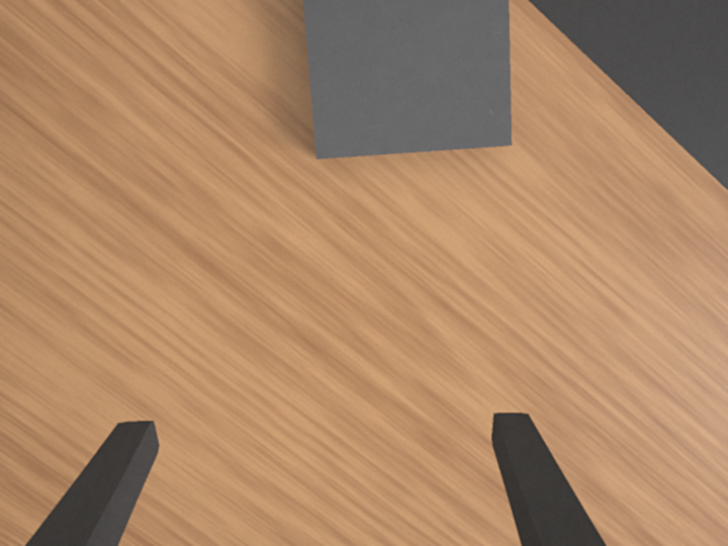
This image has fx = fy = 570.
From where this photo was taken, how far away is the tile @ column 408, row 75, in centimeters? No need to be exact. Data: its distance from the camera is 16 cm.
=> 16
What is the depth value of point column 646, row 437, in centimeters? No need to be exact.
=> 19
